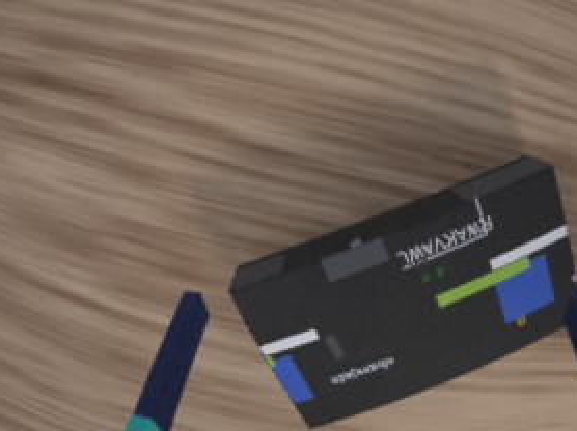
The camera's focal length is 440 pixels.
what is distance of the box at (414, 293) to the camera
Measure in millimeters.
162 millimetres
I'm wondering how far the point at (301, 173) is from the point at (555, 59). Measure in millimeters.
121 millimetres
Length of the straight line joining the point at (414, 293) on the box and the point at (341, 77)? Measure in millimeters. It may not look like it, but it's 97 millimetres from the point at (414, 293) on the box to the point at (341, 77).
97 millimetres
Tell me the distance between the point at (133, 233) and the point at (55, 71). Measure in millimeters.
87 millimetres
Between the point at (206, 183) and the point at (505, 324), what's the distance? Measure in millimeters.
150 millimetres
